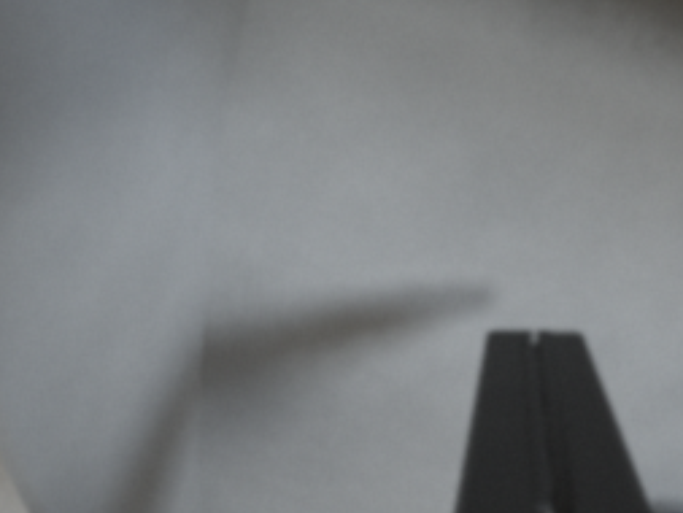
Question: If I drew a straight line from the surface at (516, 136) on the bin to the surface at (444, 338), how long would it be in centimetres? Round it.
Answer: approx. 4cm

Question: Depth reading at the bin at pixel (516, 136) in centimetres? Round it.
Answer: approx. 8cm

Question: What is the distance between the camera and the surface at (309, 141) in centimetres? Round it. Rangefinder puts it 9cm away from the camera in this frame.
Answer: 9cm

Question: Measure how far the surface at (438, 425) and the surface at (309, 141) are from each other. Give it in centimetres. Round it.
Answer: approx. 7cm

